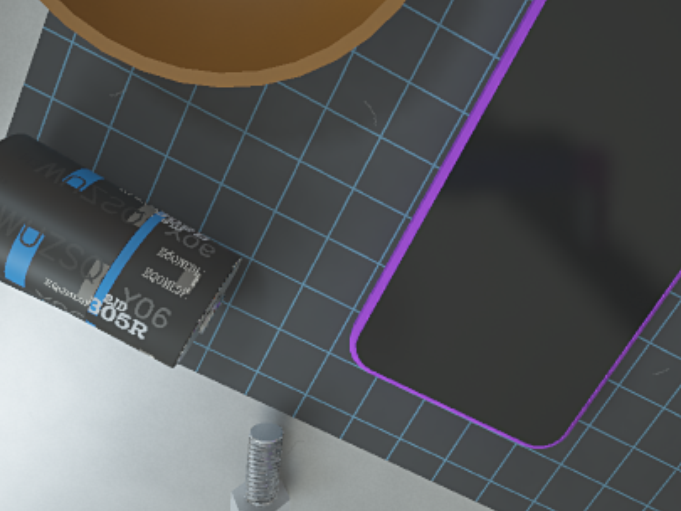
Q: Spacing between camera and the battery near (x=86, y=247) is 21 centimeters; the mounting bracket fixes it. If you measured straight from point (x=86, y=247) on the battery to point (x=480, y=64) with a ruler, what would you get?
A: about 13.5 centimeters
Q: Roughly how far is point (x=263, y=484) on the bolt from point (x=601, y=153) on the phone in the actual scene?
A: about 17.5 centimeters
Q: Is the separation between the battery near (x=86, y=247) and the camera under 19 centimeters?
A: no
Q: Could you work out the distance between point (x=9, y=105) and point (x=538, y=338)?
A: about 20 centimeters
